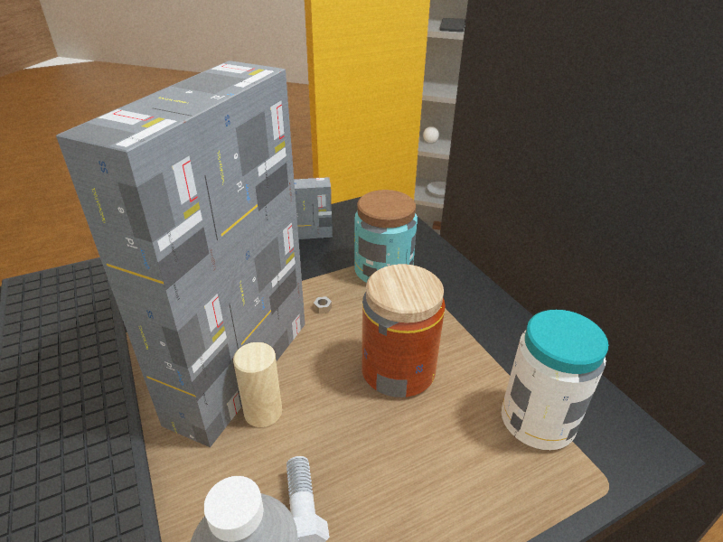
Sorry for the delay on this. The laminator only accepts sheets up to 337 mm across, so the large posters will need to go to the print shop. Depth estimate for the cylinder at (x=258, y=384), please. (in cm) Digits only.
46.2

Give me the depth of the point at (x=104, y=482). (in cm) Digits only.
43.5

